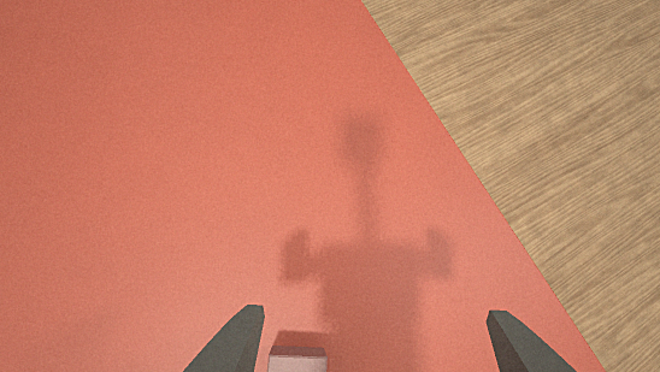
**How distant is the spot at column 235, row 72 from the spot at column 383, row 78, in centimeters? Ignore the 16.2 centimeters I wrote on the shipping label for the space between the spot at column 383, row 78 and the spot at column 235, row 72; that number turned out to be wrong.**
14.4

